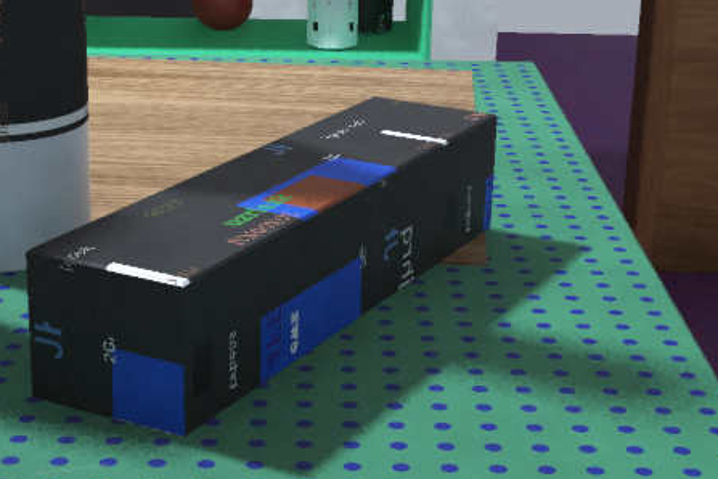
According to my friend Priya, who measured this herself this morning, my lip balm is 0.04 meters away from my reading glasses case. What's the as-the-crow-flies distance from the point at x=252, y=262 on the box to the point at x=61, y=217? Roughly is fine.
0.12 meters

